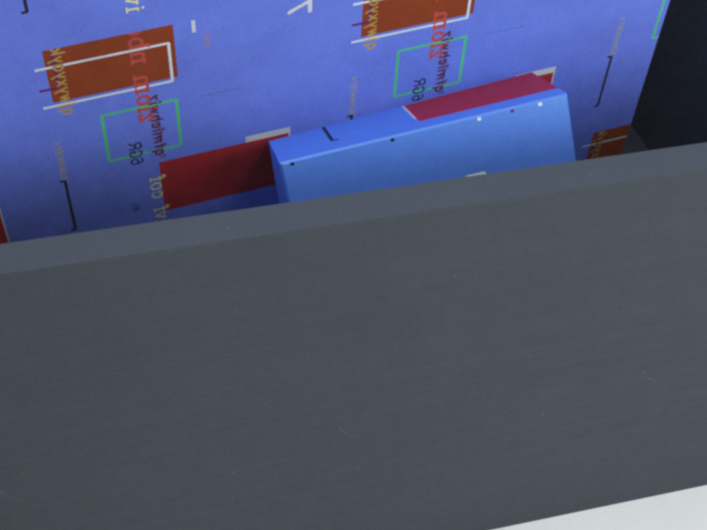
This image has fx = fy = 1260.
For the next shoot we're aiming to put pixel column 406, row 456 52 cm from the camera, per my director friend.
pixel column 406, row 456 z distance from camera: 44.3 cm.
